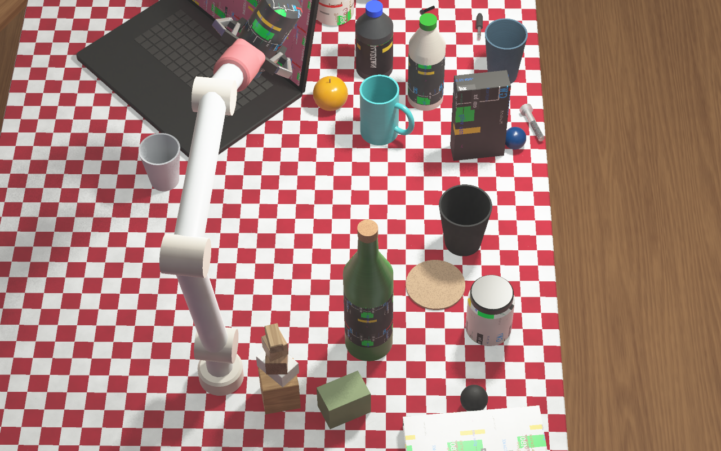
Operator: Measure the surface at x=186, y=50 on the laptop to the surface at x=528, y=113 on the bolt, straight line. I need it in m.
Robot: Approximately 0.63 m.
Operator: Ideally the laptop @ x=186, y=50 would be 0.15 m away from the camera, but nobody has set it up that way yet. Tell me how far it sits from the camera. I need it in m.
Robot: Approximately 2.83 m.
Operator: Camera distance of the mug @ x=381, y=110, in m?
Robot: Approximately 2.63 m.
